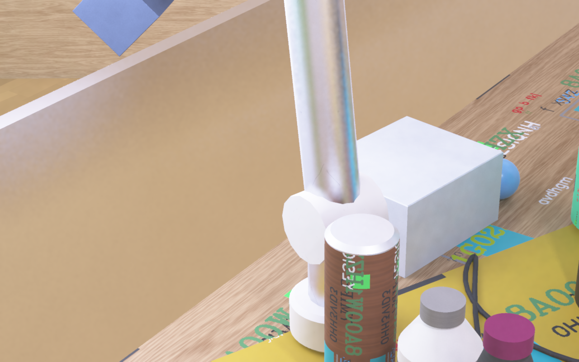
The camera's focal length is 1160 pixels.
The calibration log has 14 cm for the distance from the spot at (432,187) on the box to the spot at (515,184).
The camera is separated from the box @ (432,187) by 97 cm.
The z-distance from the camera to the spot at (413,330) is 75 cm.
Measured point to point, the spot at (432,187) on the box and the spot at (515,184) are 14 cm apart.
